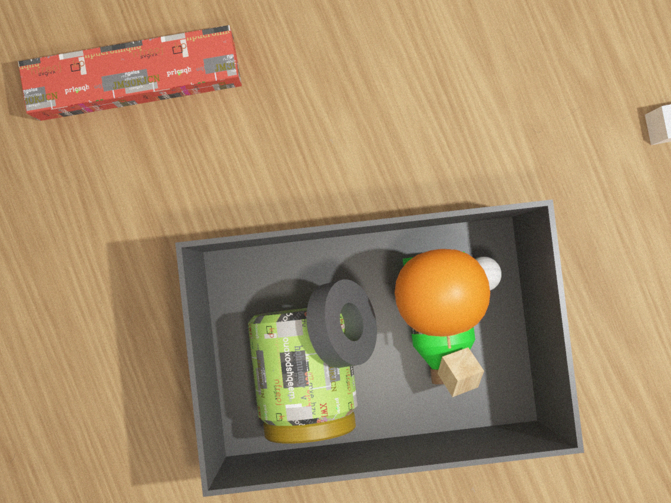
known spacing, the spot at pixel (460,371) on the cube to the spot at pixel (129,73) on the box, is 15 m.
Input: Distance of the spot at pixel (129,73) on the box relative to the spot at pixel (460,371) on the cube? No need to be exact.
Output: 15 m can't be right. It looks like about 15 inches.
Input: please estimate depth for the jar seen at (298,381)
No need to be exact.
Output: 26 inches.
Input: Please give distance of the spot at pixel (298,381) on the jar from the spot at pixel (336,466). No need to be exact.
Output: 3 inches.
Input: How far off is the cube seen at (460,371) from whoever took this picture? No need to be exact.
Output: 26 inches.
